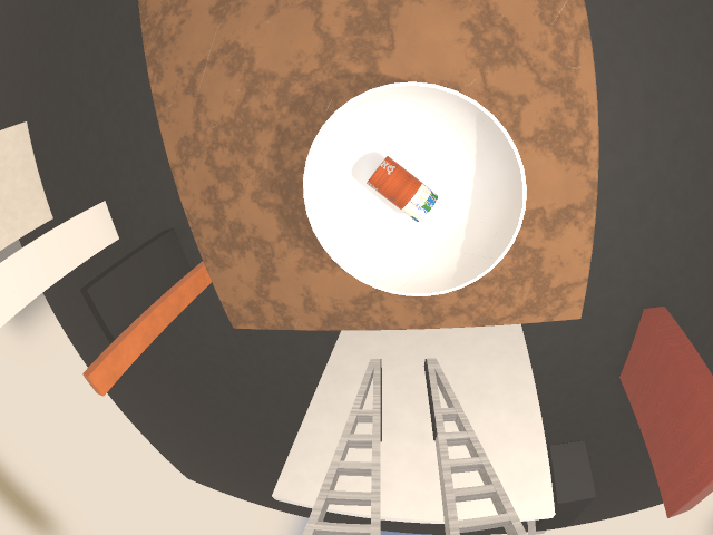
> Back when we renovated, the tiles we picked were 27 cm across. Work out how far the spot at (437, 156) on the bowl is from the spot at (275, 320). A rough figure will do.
Approximately 31 cm.
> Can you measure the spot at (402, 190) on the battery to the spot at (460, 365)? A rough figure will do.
Just about 59 cm.
